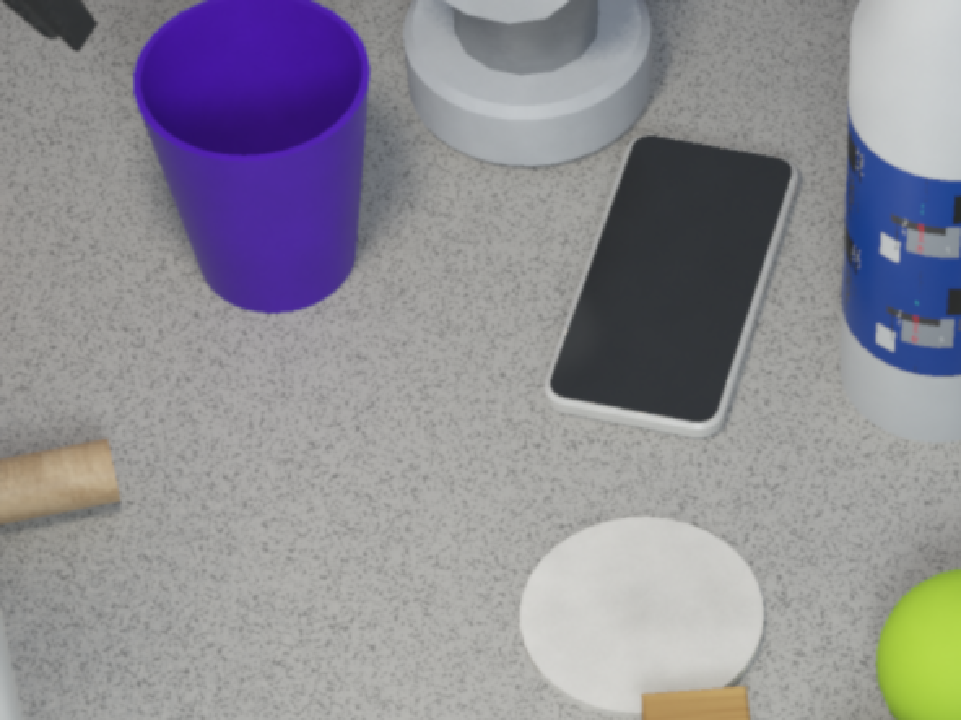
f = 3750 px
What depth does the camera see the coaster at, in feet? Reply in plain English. I'd say 4.6 ft.
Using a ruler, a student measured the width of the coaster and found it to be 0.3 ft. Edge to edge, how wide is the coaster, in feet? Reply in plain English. I'll go with the given 0.3 ft.
